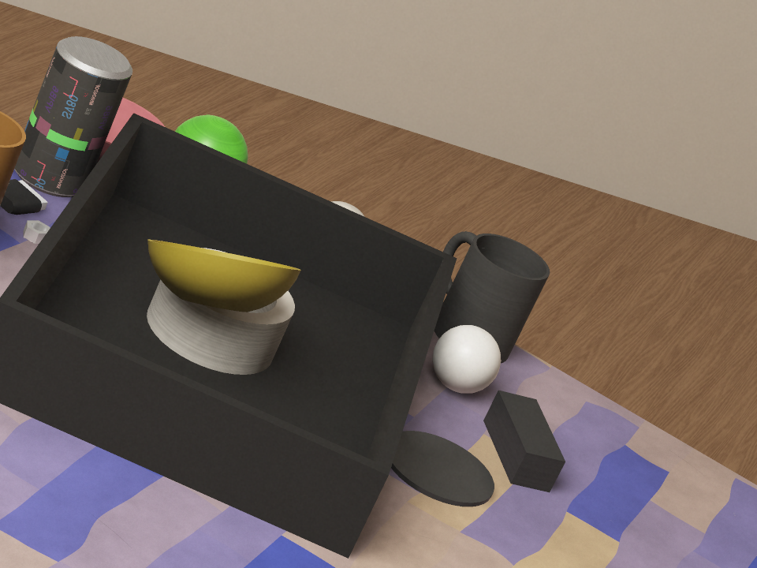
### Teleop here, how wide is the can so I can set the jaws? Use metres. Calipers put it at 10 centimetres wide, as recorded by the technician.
0.1 metres

